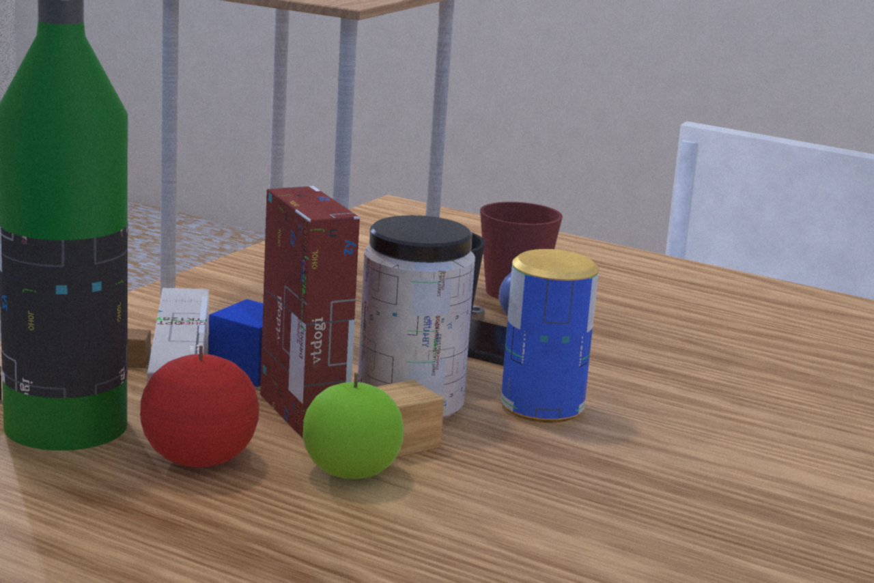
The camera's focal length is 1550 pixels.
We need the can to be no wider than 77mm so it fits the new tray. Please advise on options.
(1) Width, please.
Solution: About 64mm.
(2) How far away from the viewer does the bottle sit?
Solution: About 1042mm.
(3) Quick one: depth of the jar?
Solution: About 1140mm.
